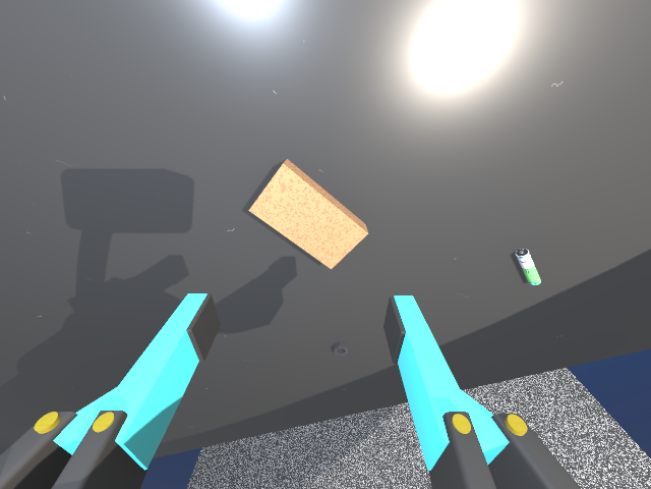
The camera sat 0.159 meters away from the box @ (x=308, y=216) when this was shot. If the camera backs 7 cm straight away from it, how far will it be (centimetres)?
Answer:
22.9 cm
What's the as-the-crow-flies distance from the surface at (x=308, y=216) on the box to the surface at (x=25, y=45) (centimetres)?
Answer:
approximately 17.9 cm
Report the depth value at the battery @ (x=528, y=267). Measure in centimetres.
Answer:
approximately 18.6 cm
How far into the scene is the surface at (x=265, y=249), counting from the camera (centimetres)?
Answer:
approximately 19.2 cm
